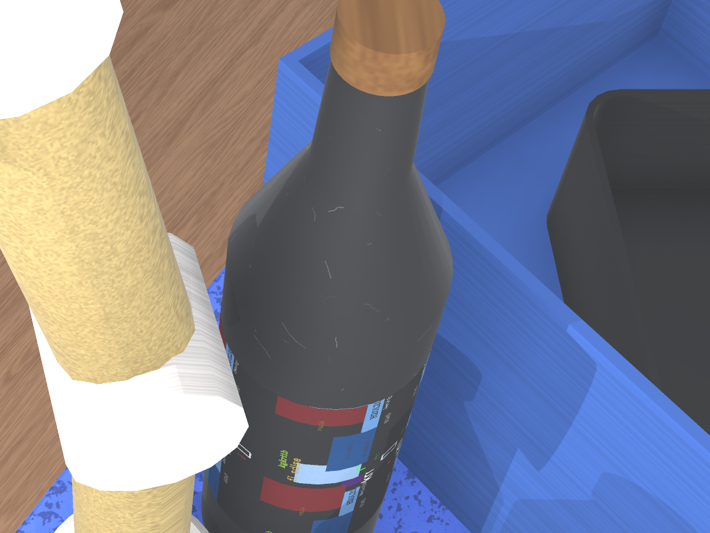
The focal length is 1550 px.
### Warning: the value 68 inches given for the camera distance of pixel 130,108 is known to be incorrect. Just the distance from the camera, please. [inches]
63.9

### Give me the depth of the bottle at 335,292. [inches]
19

